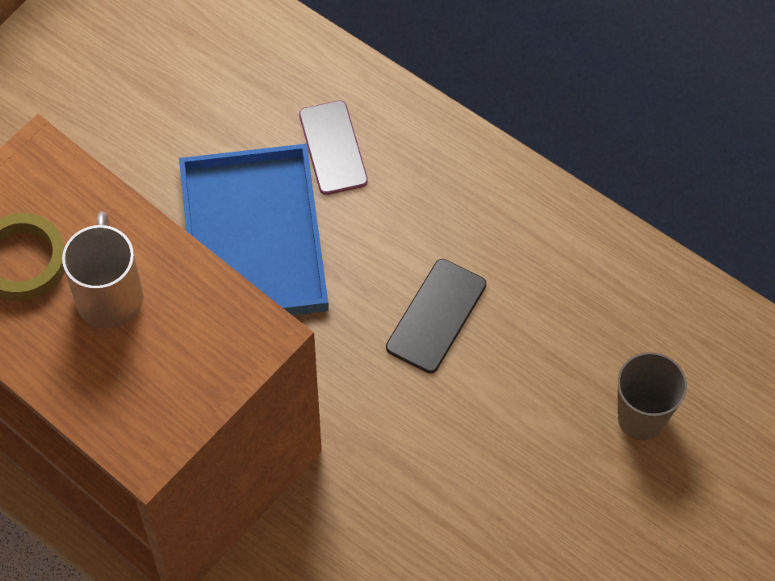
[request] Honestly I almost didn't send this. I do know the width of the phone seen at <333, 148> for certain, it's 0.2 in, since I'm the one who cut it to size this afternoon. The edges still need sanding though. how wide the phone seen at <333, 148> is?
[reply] About 0.2 feet, going by the photo. Is 0.2 in a typo?
